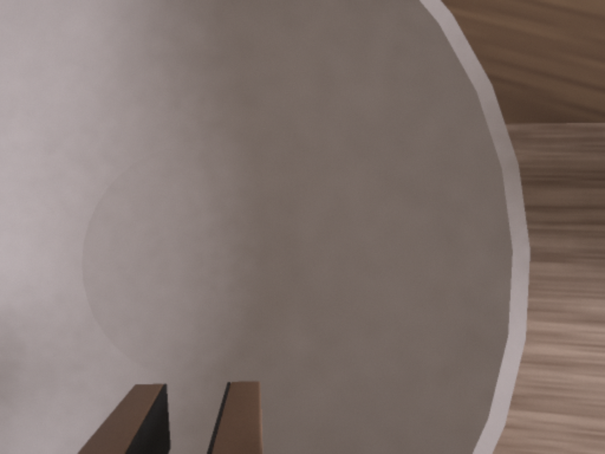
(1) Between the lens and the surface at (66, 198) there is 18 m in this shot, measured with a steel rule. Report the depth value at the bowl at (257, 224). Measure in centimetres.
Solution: roughly 16.3 cm
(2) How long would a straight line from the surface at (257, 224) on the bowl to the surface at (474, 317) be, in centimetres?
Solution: roughly 7.5 cm
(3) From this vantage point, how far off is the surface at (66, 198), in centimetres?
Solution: I think there's been a mix-up: it looks like 17.5 cm, not 18 m.
